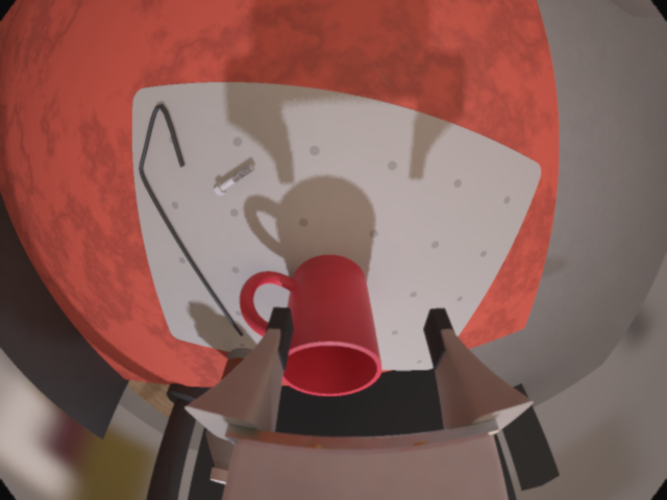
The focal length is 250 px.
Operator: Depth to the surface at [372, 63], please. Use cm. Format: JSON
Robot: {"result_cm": 13.4}
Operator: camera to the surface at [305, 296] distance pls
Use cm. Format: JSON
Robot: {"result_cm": 16.9}
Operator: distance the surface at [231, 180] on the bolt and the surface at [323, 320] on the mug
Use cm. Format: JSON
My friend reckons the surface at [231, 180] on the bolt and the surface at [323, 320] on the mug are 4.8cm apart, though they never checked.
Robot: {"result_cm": 11.6}
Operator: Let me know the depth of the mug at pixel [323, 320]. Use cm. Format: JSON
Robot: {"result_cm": 14.5}
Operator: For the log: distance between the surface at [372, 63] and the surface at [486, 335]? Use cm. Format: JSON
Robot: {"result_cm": 33.1}
